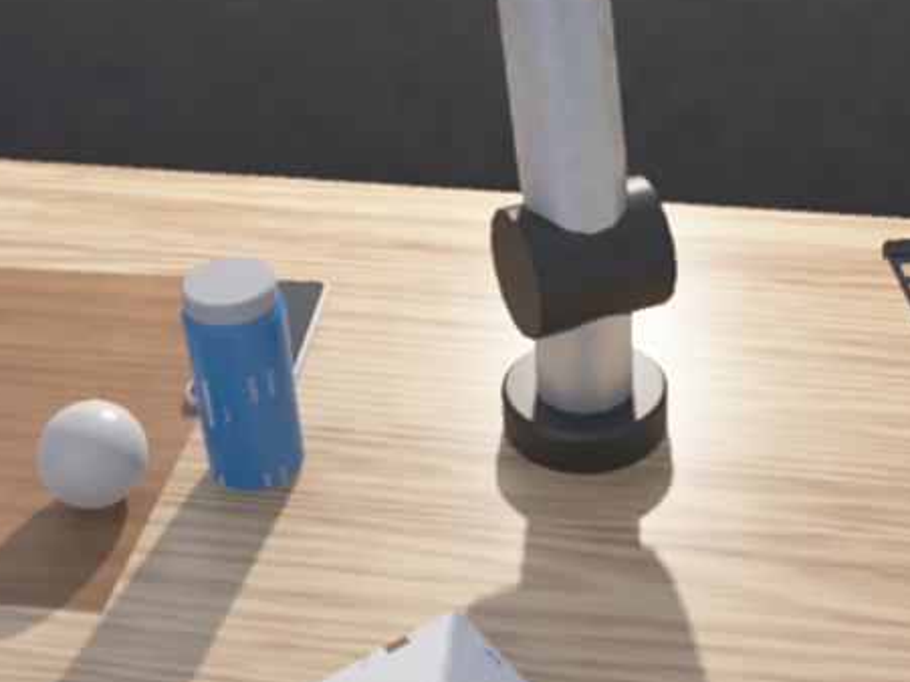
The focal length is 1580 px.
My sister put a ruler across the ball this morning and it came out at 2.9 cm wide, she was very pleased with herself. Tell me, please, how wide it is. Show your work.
Real size = 2.9 cm (given)
There's nothing to calculate: the width is 2.9 cm.
